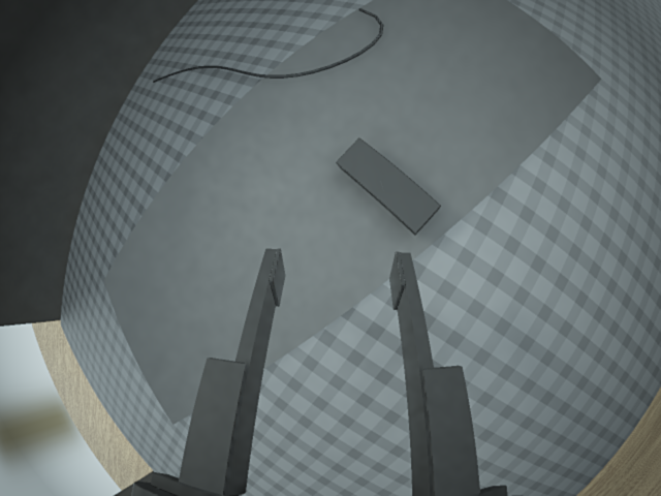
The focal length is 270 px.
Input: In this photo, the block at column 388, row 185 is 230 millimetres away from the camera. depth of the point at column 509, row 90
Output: It's 214 millimetres away.
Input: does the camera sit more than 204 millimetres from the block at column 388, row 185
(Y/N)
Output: Y
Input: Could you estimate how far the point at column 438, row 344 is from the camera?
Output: 231 millimetres.
